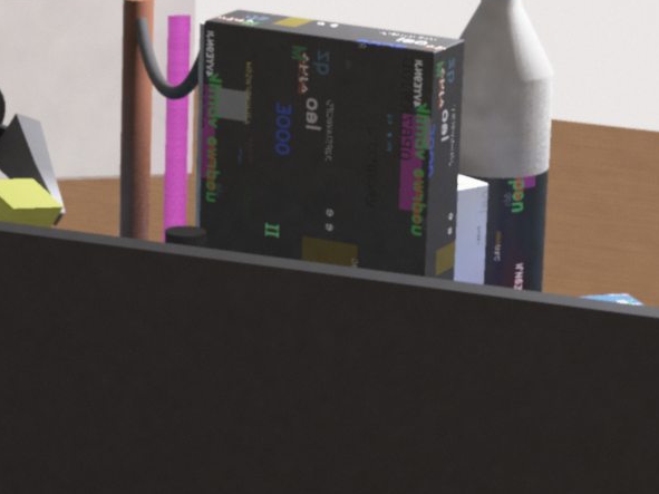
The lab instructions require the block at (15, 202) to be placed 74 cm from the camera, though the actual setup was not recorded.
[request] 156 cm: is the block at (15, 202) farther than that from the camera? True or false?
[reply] True.
